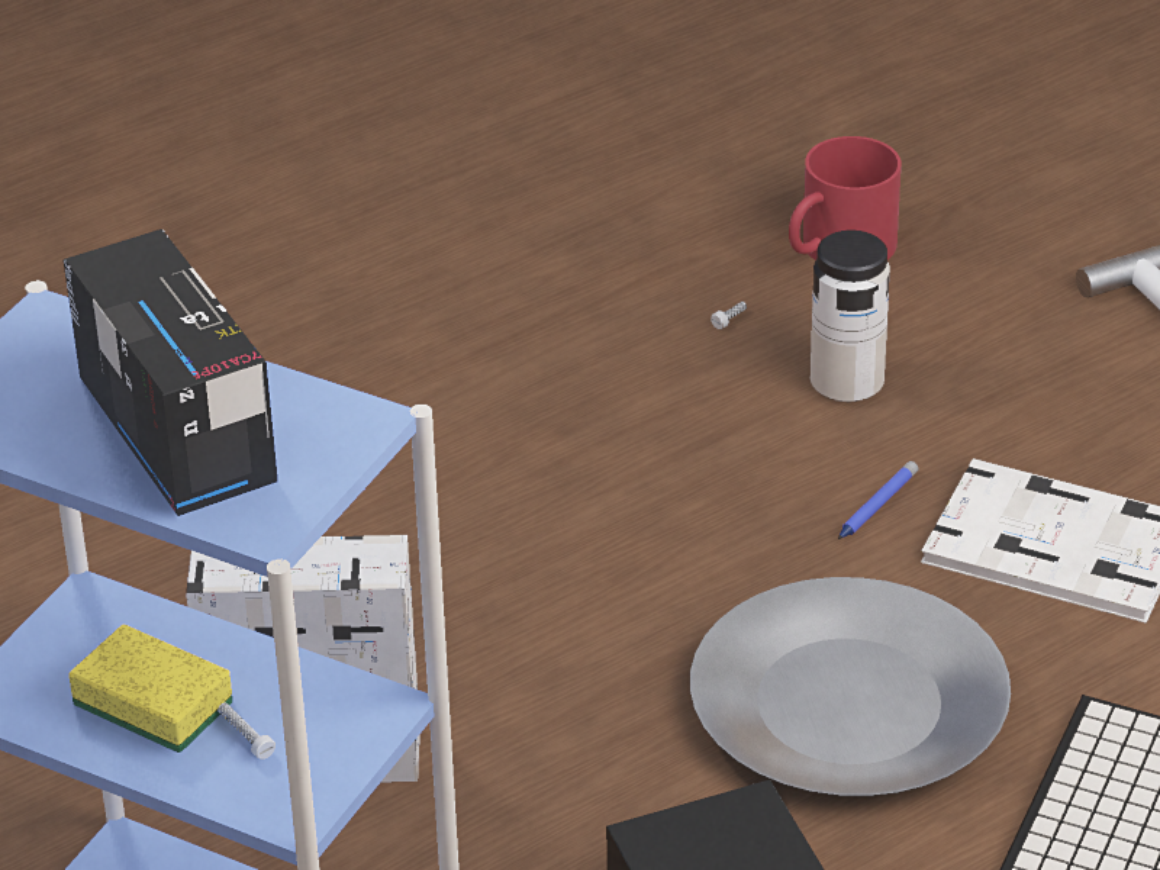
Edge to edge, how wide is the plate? 0.24 metres
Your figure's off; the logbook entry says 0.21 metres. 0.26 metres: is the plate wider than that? no
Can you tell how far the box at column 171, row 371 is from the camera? 1.64 metres
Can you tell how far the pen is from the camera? 2.33 metres
